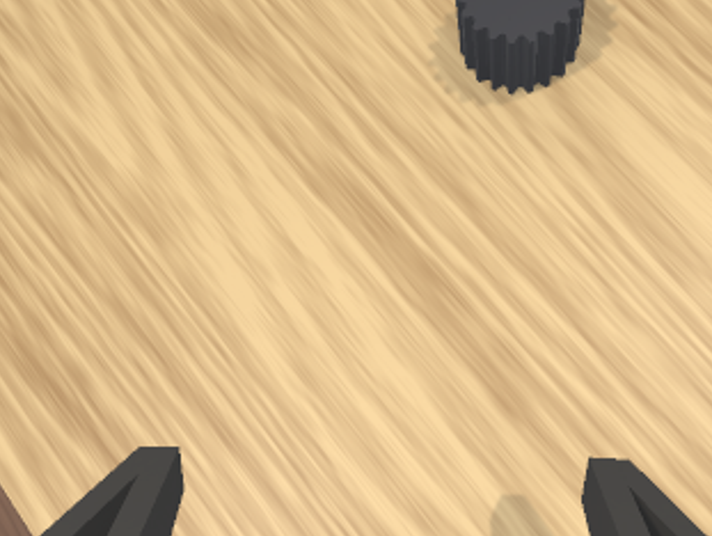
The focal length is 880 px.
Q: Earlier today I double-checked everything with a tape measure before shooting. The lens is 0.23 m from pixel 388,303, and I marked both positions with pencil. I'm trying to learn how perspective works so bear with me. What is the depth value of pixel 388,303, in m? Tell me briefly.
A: 0.23 m from the camera.
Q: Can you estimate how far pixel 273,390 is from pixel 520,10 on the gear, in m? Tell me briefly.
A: Straight line: 0.113 m.
